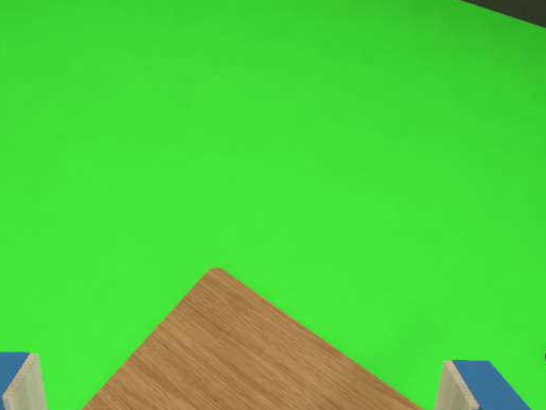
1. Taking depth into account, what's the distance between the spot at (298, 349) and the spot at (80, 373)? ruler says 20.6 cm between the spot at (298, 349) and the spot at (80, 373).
20.6 cm
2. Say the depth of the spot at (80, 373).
46.3 cm
